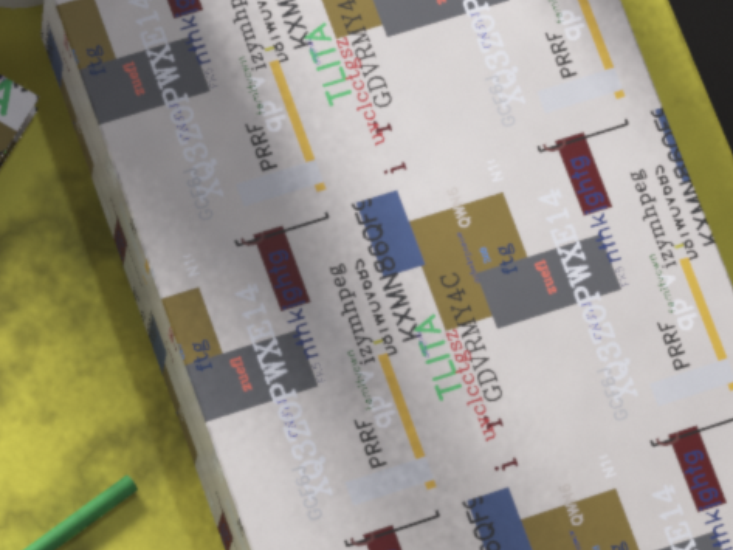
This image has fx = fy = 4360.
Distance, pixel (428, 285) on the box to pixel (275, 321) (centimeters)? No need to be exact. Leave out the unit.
6

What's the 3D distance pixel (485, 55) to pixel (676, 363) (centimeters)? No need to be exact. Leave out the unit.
13

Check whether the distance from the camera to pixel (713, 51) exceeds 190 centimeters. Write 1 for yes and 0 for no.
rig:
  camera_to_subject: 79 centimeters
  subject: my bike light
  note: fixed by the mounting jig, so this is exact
1

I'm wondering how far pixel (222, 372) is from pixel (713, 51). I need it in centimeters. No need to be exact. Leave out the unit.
93

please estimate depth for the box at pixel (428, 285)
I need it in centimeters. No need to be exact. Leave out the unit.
151

